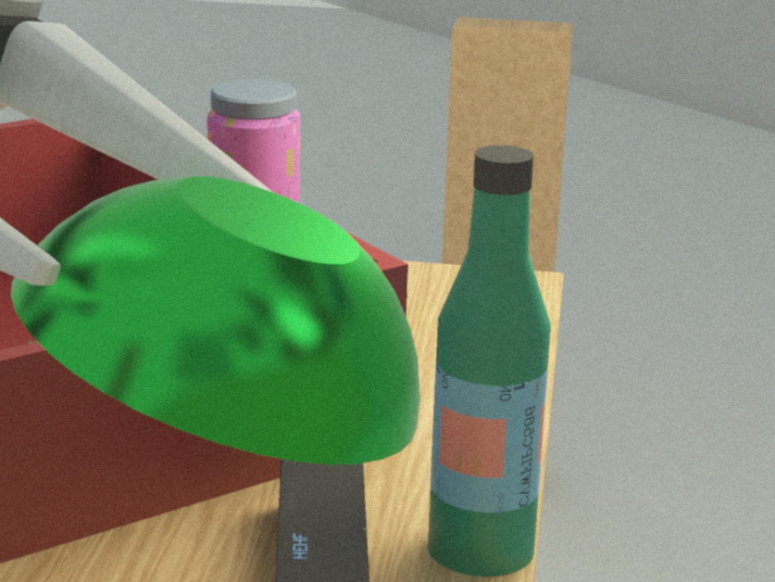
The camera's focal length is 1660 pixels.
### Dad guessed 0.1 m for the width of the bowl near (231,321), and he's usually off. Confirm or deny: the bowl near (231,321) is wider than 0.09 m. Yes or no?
no

